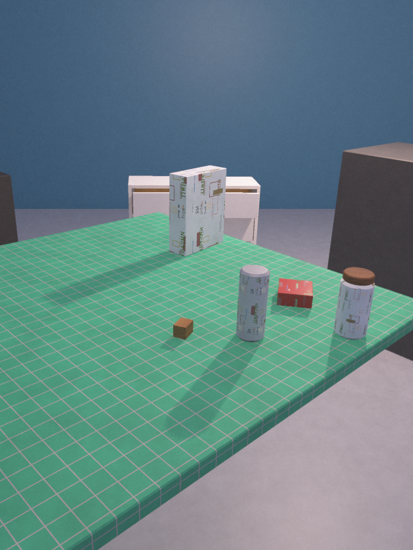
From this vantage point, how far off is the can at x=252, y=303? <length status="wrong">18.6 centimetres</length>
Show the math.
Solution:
Actual span ≈ 14.0 cm
Edges: (250, 342), (255, 264)
Span in pixels = √((255 − 250)² + (342 − 264)²) = 78 px
Focal length ≈ 510 px
Distance = focal length × actual span / span in pixels = 510 × 14.0 / 78 = 91.5 cm
